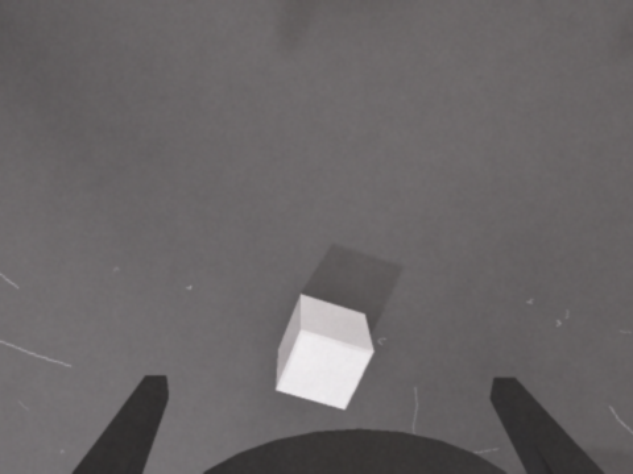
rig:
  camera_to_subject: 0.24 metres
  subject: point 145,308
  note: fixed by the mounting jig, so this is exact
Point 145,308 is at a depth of 0.24 metres.
